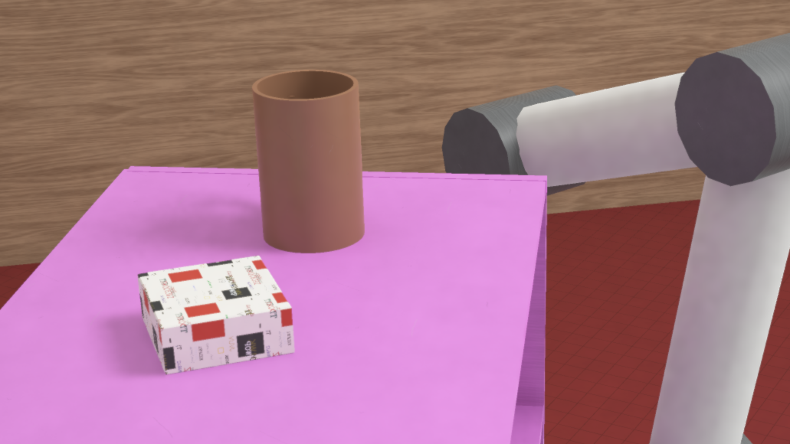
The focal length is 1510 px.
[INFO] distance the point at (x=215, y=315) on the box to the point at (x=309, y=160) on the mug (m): 0.165
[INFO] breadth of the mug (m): 0.067
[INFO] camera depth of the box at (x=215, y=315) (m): 0.843
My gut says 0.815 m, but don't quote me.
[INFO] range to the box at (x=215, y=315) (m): 0.843
